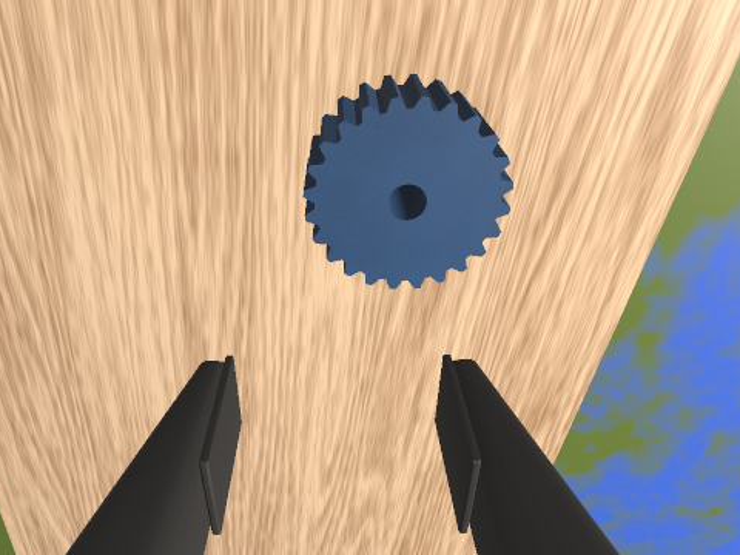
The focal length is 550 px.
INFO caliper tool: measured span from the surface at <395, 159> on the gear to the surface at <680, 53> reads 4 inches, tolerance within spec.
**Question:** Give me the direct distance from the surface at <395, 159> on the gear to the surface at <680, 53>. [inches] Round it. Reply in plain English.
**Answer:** Straight line: 4 inches.

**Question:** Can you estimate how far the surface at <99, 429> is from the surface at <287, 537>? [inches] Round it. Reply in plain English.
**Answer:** It comes to 5 inches.

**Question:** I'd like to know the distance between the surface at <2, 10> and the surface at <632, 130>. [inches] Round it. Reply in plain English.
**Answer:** It comes to 8 inches.

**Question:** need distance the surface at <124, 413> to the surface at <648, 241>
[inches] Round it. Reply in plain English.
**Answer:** It comes to 10 inches.

